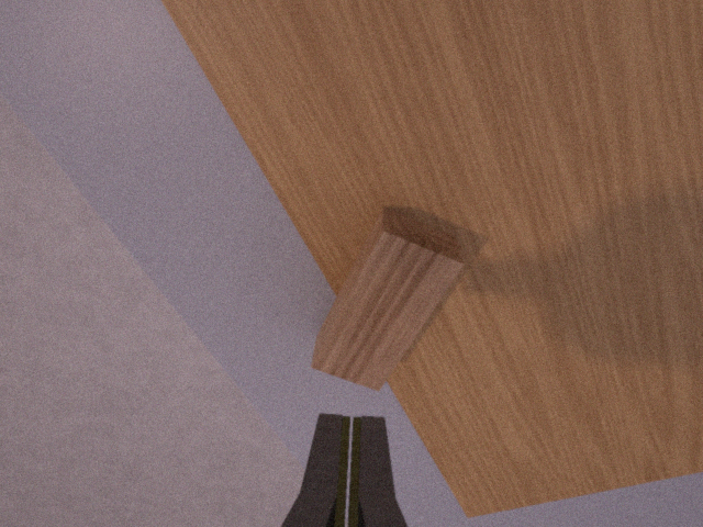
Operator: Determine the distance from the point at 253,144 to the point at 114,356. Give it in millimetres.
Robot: I get 1400 mm.
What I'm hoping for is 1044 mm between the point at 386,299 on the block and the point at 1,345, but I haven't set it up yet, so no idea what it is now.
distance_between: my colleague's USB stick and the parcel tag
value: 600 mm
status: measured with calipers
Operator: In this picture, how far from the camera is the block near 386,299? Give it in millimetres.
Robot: Estimated at 176 mm.
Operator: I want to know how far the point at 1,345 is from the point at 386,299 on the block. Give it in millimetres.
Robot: My estimate is 1596 mm.
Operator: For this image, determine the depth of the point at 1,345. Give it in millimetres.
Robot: The depth is 1367 mm.
